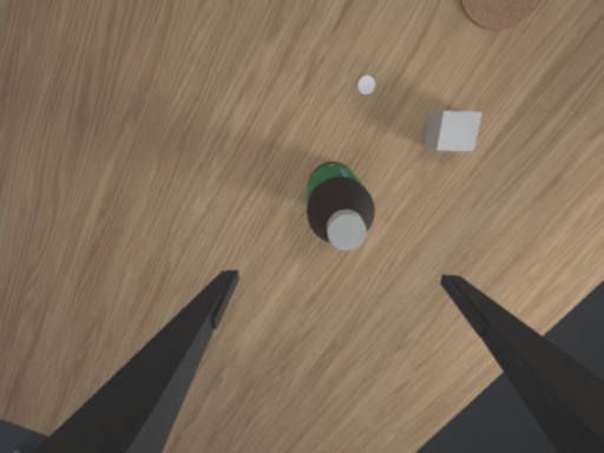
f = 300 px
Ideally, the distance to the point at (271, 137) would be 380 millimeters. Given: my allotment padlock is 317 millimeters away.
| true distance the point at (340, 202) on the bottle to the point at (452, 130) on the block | 169 millimeters. |
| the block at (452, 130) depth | 319 millimeters. |
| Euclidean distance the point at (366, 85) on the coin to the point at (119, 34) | 282 millimeters. |
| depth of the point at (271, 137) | 364 millimeters. |
